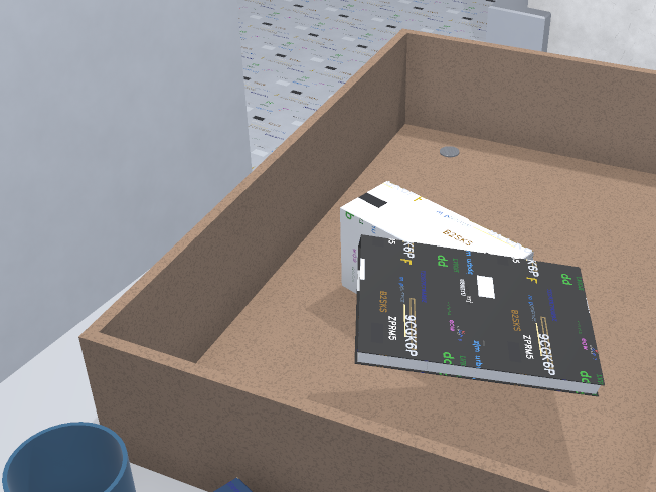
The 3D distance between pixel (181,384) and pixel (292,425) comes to 8.5 centimetres.
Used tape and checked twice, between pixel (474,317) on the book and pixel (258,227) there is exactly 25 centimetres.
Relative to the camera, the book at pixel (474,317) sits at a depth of 71.9 centimetres.
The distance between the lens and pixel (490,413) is 77.5 centimetres.
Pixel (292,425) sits 63.2 centimetres from the camera.
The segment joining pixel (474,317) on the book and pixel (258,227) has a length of 25 centimetres.
